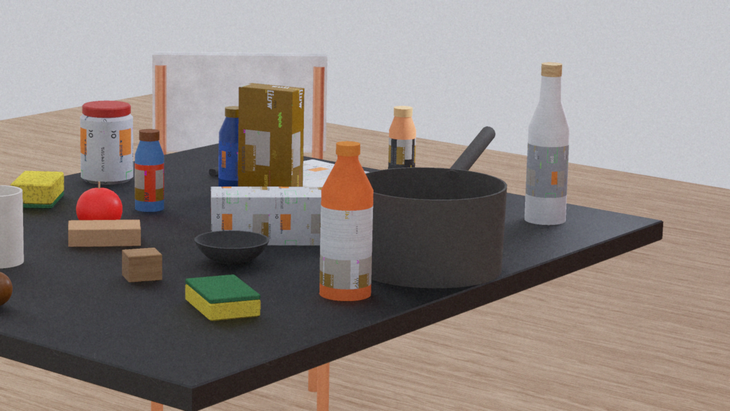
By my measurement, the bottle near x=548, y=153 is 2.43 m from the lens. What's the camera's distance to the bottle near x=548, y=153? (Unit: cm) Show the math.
Distance = 243.0 cm (your figure)
There's nothing to calculate: the depth is 243.0 cm.
